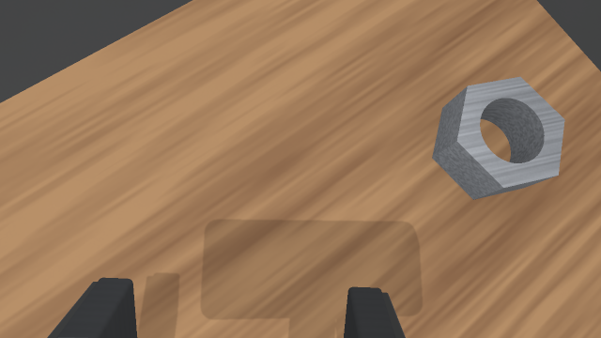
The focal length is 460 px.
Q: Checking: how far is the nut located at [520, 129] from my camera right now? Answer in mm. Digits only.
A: 177
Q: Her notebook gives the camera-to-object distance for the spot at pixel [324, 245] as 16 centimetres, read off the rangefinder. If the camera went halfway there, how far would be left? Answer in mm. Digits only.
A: 80
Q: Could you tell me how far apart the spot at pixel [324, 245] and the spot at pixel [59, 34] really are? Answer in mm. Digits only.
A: 121
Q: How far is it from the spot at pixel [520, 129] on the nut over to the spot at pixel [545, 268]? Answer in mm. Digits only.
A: 52
